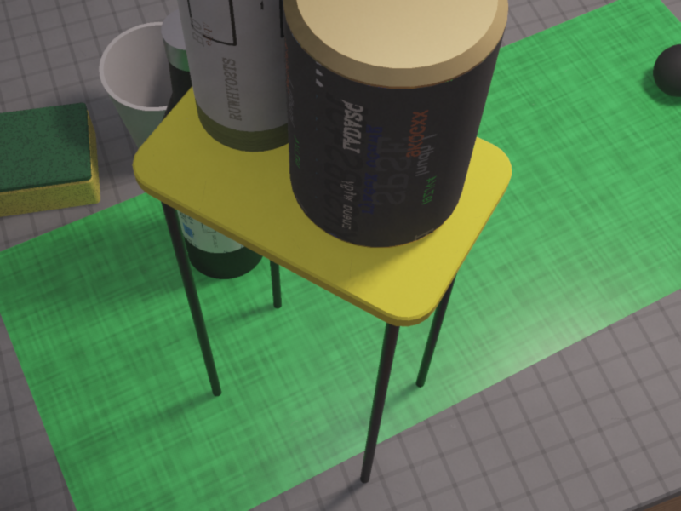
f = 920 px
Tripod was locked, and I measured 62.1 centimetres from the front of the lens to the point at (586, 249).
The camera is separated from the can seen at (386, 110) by 26.4 centimetres.
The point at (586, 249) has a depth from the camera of 62.1 centimetres.
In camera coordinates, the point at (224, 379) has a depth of 57 centimetres.
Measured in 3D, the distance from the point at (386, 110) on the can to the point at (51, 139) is 40.5 centimetres.
